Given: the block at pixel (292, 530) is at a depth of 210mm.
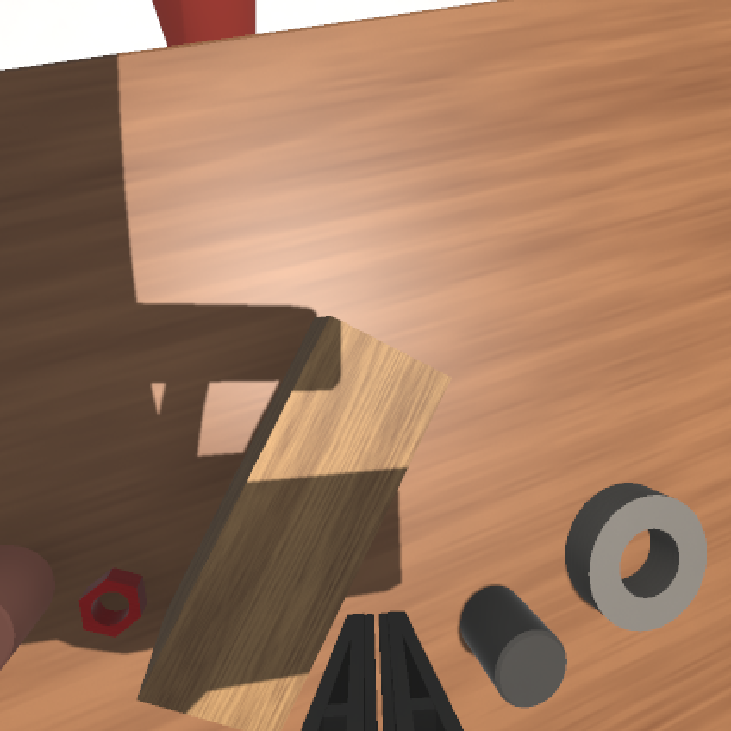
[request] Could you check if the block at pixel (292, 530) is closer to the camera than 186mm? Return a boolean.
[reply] False
